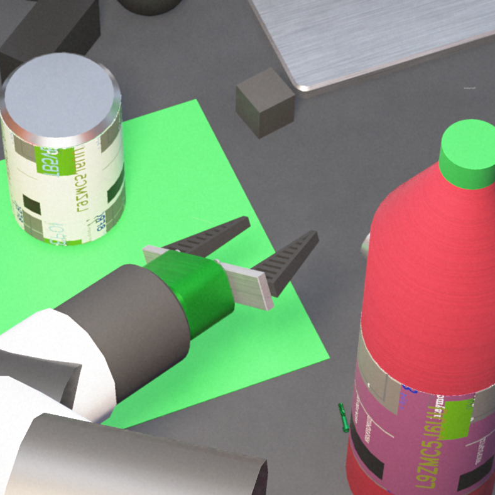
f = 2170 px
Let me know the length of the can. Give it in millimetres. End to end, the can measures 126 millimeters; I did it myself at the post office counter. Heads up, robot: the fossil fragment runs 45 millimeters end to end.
126 millimeters
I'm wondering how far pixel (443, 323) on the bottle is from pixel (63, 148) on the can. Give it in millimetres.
Approximately 307 millimeters
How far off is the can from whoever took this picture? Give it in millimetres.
Approximately 1288 millimeters
